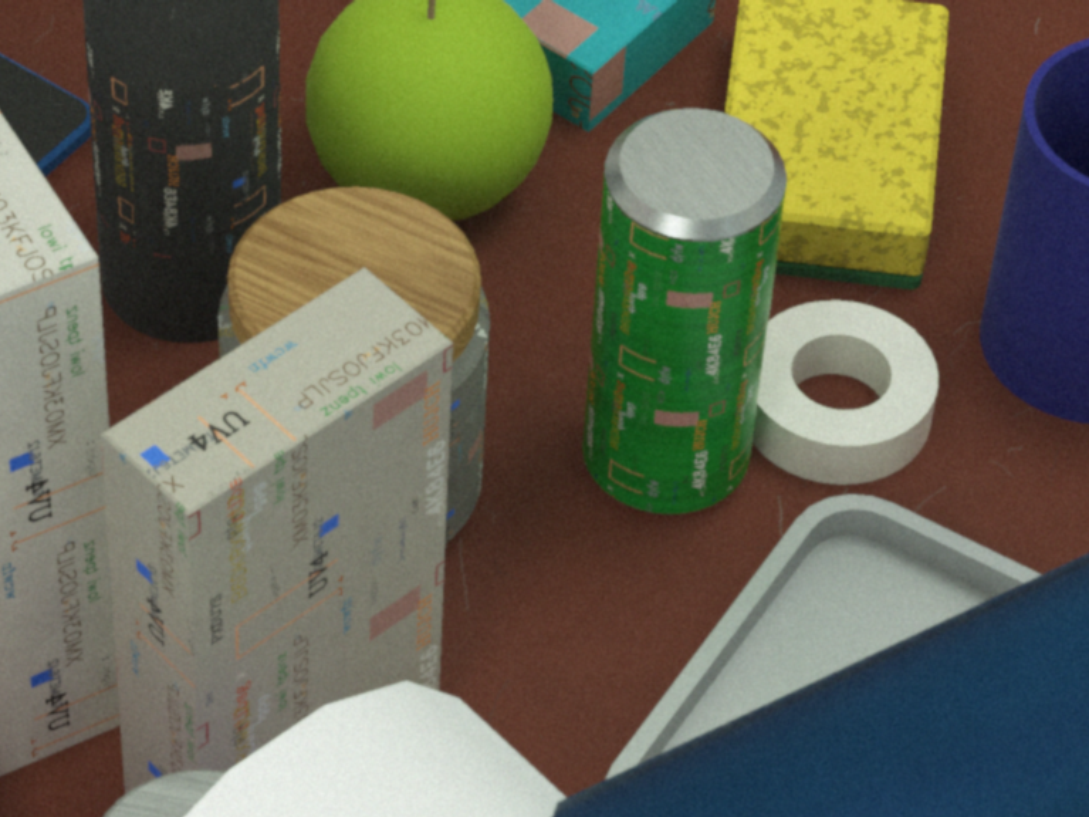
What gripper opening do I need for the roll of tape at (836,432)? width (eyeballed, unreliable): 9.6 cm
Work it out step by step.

Depth ≈ 122.5 cm
Edges: (760, 382), (933, 405)
Size in the image = √((933 − 760)² + (405 − 382)²) = 175 px
Focal length ≈ 3880 px
Physical size = depth × size in the image / focal length = 122.5 × 175 / 3880 = 5.5 cm
